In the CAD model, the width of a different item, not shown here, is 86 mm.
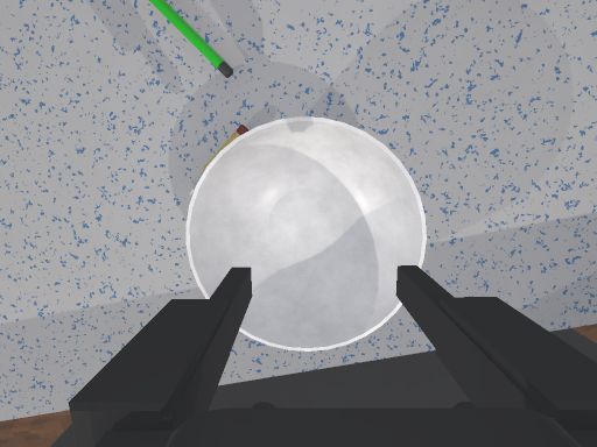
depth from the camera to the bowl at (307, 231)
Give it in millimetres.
301
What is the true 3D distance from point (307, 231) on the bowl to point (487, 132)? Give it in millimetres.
197
